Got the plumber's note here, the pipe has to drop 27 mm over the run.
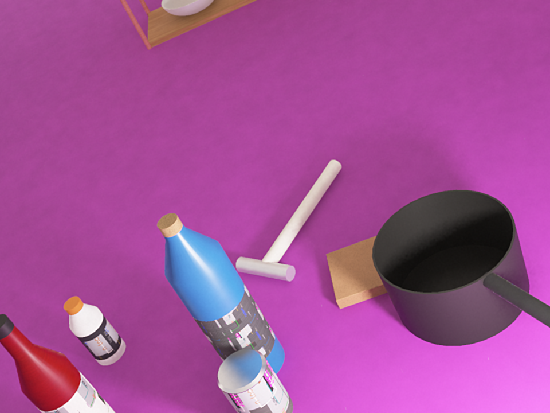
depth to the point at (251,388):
1056 mm.
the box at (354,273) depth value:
1262 mm.
